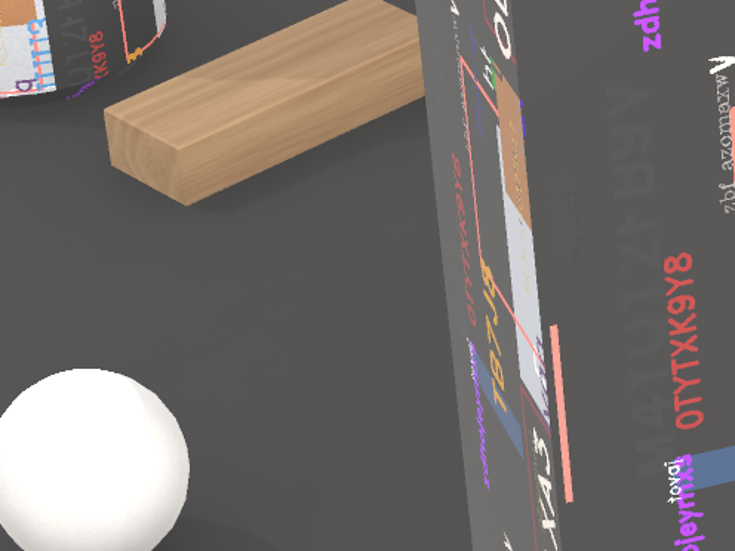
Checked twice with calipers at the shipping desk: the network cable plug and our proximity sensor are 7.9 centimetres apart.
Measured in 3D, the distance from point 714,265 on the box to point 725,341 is 1.4 centimetres.
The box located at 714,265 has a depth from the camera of 67.3 centimetres.
